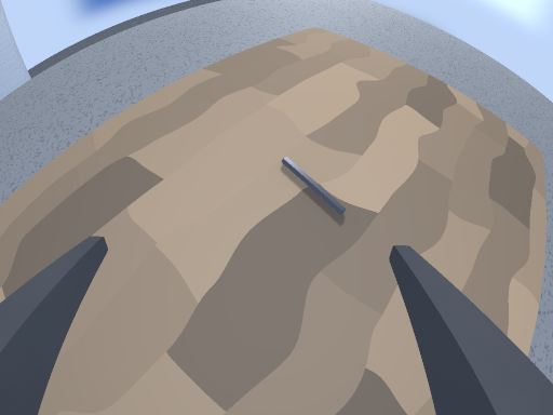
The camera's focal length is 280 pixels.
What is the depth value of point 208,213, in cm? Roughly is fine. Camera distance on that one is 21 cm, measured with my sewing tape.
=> According to the information above, 21 cm.
